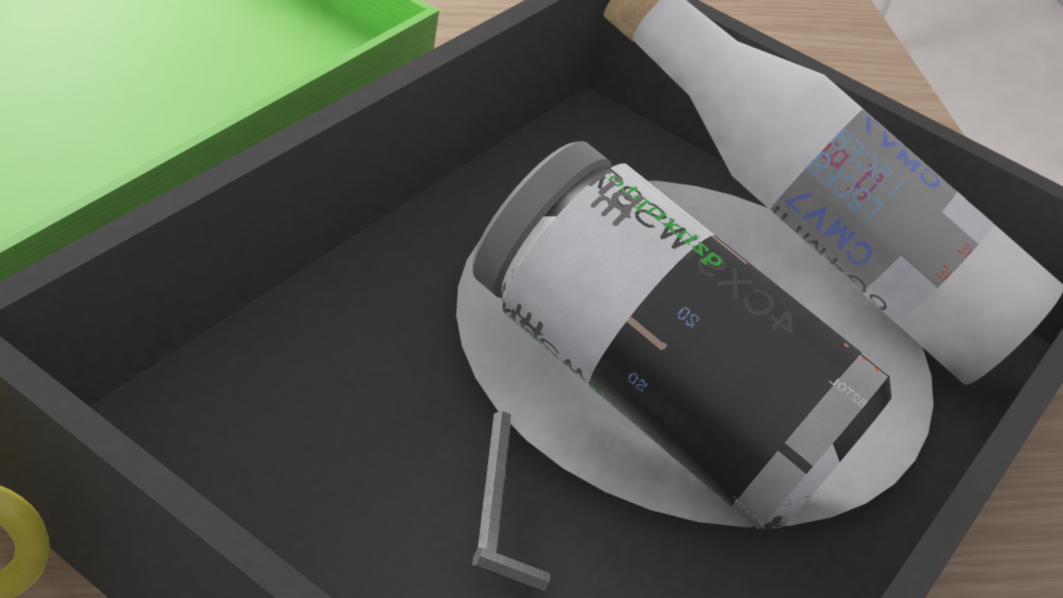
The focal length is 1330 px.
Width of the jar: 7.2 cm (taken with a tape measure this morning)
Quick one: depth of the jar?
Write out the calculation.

Real size = 7.2 cm (from the question)
Edge pixels: (611, 404), (737, 253)
Size in the image = √((737 - 611)² + (404 - 253)²) = 197 px
Distance from the camera = focal length · real size / size in the image = 1330 · 7.2 / 197 = 48.6 cm
